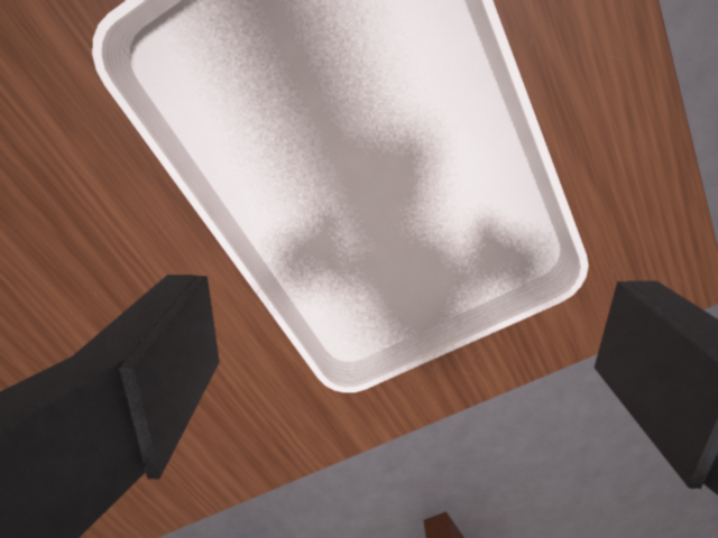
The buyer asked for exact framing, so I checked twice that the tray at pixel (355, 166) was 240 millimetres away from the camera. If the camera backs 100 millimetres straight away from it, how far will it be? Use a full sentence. Going by the figure you gave, it's 340 millimetres.
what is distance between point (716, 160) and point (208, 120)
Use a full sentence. A straight line from point (716, 160) to point (208, 120) would be 1145 millimetres long.
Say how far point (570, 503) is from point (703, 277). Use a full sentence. A straight line from point (570, 503) to point (703, 277) would be 1433 millimetres long.
